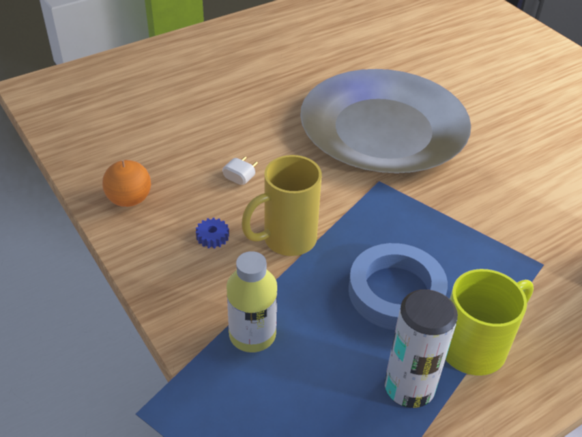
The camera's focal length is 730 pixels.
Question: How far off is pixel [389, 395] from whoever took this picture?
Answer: The camera is separated from pixel [389, 395] by 76 centimetres.

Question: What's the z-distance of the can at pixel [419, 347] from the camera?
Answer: The can at pixel [419, 347] is at a depth of 68 centimetres.

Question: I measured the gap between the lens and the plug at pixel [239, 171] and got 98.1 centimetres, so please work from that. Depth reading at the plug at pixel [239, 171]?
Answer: In camera coordinates, the plug at pixel [239, 171] has a depth of 98.1 centimetres.

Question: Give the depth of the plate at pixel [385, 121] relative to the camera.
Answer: Relative to the camera, the plate at pixel [385, 121] sits at a depth of 109.7 centimetres.

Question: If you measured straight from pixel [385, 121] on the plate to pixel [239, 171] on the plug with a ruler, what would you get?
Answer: The 3D distance between pixel [385, 121] on the plate and pixel [239, 171] on the plug comes to 25.4 centimetres.

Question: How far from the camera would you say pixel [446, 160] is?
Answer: The camera sees pixel [446, 160] at a depth of 100.6 centimetres.

